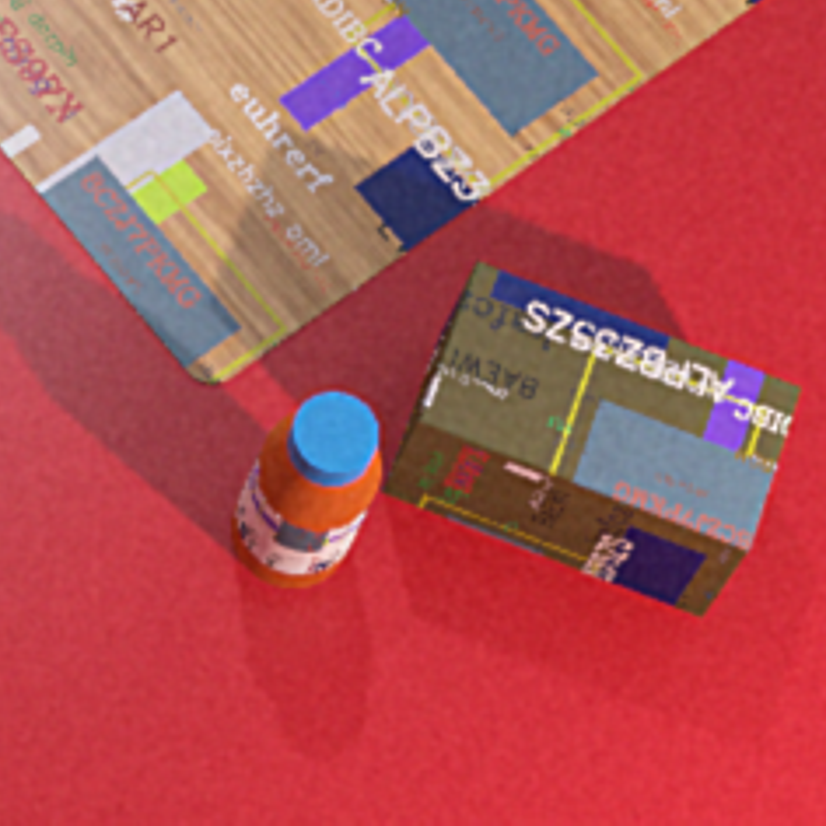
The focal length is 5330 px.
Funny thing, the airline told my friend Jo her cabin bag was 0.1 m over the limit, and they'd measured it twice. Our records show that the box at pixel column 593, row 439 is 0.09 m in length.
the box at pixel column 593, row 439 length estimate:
0.09 m
